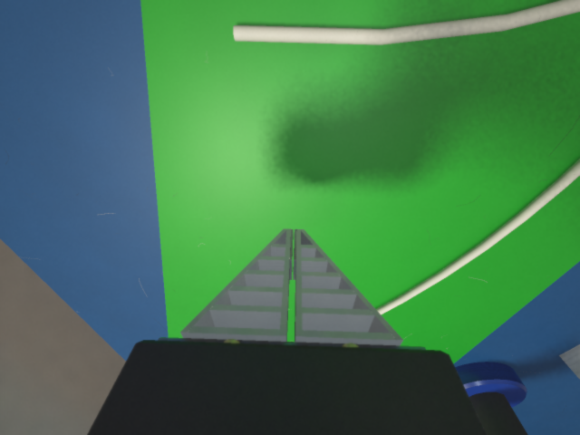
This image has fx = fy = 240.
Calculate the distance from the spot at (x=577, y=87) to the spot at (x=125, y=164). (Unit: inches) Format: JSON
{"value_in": 10.5}
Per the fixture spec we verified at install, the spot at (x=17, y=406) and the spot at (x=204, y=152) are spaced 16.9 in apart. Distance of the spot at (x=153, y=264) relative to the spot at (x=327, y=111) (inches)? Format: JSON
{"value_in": 7.5}
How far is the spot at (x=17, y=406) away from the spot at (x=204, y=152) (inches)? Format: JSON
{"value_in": 16.9}
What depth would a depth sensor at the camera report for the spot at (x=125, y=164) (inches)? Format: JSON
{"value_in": 6.4}
